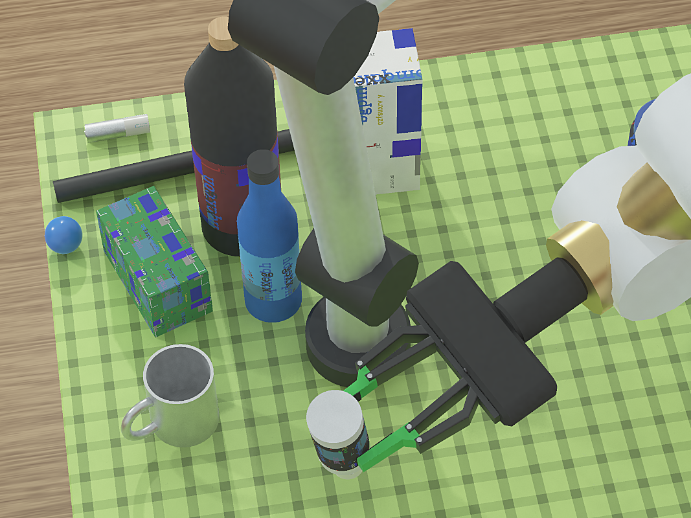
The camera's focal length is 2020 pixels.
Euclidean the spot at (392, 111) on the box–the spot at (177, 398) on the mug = 0.37 m.
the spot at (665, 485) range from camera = 1.97 m.
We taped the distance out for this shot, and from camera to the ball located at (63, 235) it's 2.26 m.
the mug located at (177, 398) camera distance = 2.17 m.
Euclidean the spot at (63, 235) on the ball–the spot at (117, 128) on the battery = 0.18 m.
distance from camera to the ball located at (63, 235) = 2.26 m.
